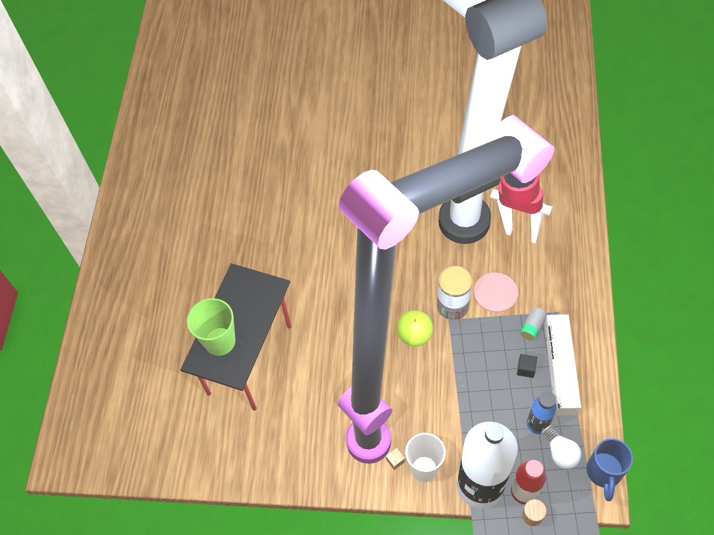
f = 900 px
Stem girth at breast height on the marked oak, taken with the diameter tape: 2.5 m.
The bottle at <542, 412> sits 1.65 m from the camera.
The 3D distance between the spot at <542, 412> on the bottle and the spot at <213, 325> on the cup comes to 0.63 m.
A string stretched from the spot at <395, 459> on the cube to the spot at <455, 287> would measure 0.35 m.
